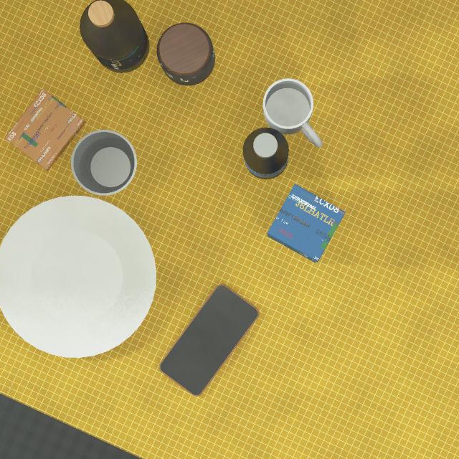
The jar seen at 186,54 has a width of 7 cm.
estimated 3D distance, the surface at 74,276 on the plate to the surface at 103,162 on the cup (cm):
16
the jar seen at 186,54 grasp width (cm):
7
